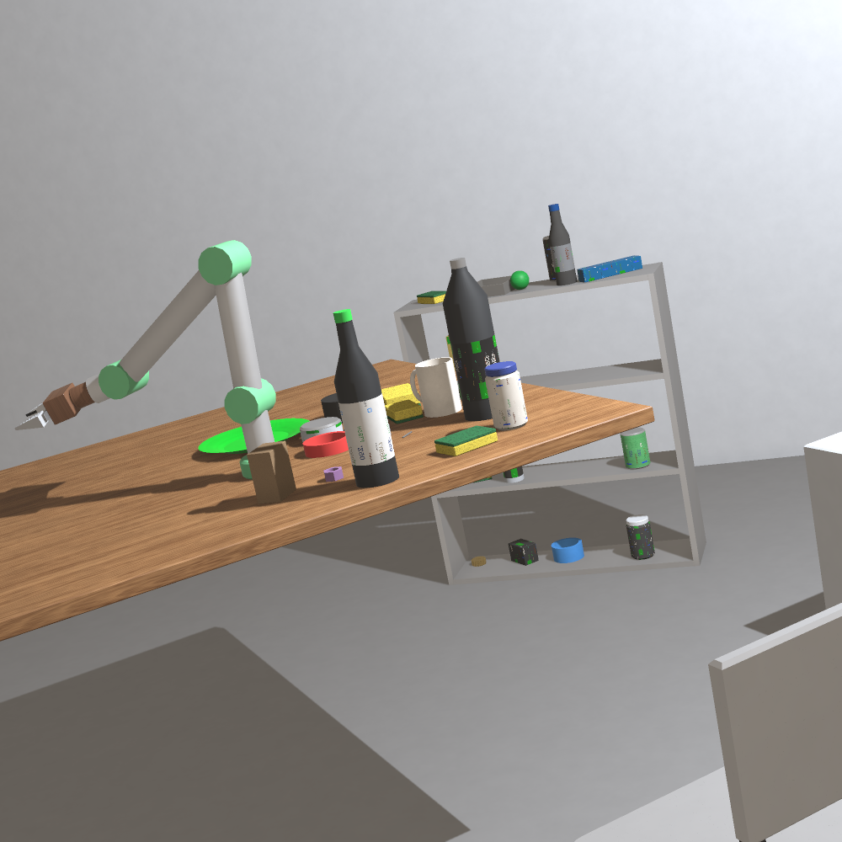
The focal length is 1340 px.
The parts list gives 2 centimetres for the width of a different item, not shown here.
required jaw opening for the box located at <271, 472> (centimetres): 7
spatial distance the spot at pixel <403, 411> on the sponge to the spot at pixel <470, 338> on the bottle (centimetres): 24
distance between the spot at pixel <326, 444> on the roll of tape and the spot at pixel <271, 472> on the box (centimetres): 27
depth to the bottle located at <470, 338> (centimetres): 256
